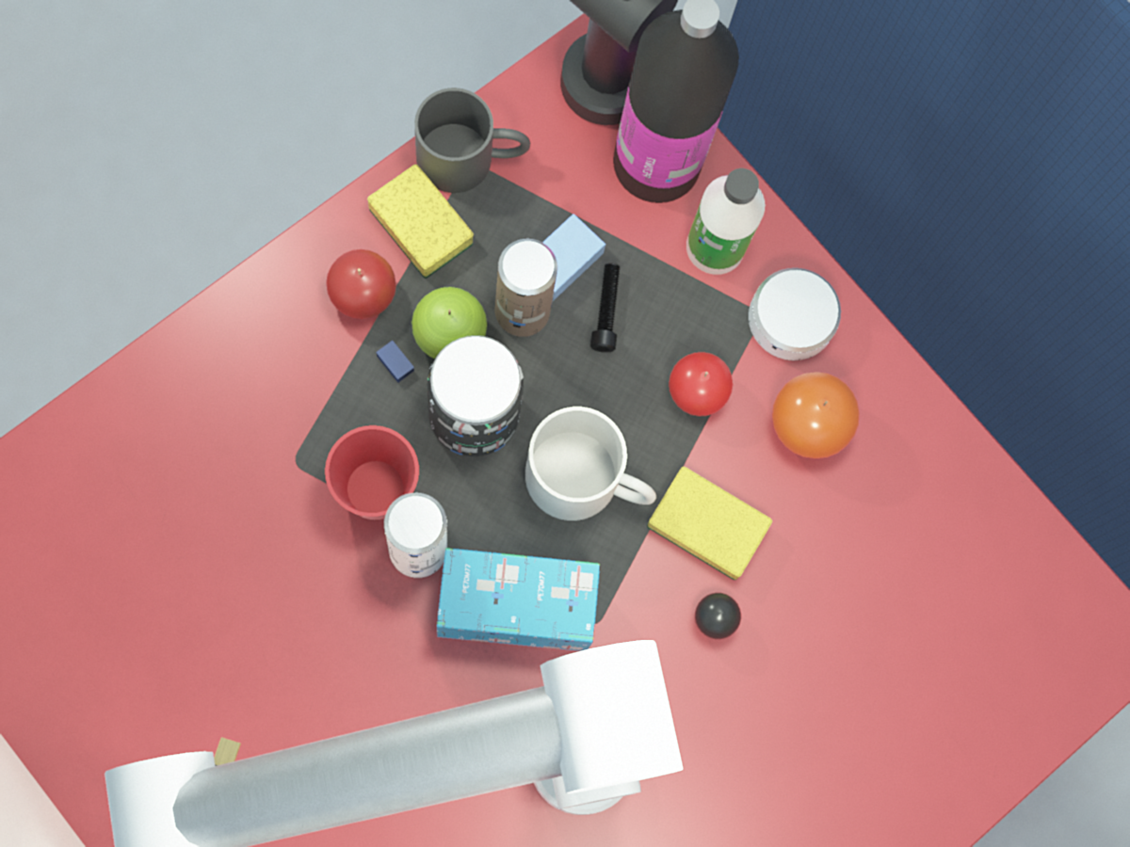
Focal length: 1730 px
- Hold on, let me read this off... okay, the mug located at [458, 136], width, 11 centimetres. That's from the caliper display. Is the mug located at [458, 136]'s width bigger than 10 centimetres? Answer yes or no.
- Yes.
